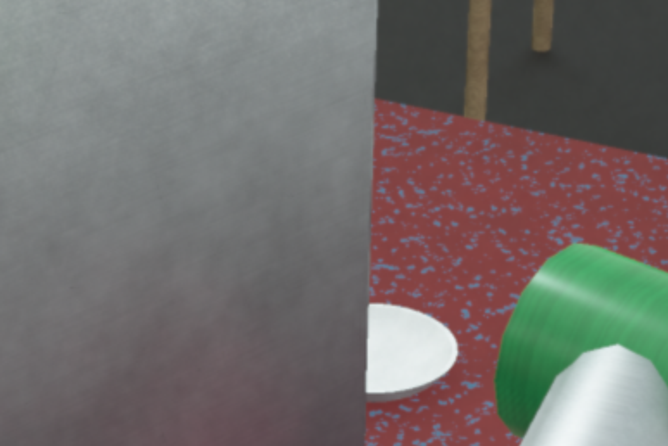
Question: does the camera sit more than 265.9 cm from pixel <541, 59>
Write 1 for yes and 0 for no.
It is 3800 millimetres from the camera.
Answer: 1

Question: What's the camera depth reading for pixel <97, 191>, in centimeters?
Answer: 125.2 cm

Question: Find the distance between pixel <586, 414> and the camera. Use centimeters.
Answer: 98.6 cm

